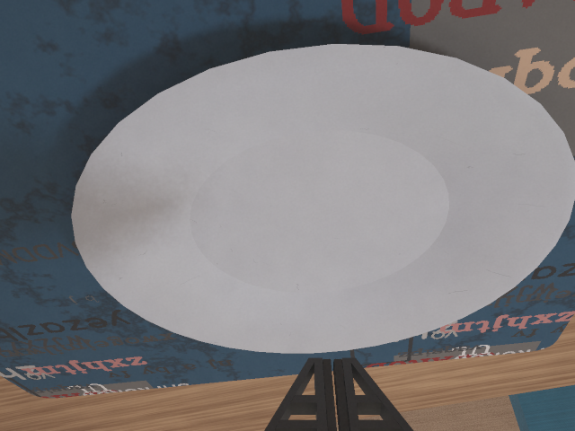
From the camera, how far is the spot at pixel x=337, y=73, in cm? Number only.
12.9
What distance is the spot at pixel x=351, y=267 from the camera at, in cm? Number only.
22.3
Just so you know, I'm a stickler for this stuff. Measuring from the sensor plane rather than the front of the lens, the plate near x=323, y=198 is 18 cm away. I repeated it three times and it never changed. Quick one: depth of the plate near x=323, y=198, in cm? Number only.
18
